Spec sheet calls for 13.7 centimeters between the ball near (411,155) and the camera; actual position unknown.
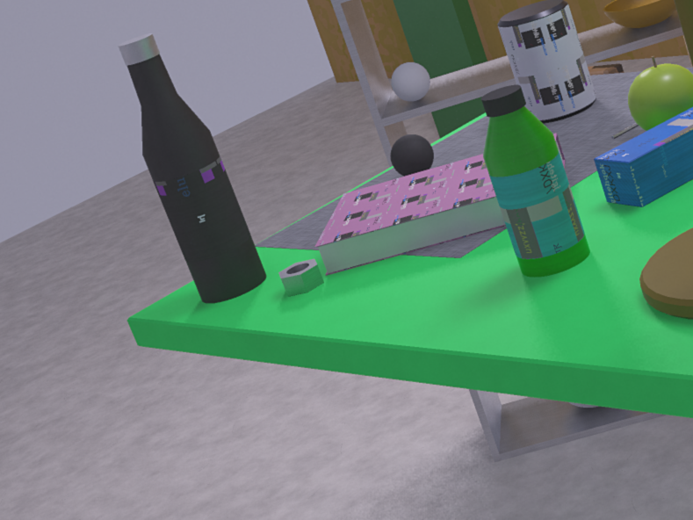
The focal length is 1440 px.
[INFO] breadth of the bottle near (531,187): 5.2 centimeters.
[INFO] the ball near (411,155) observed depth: 138.9 centimeters.
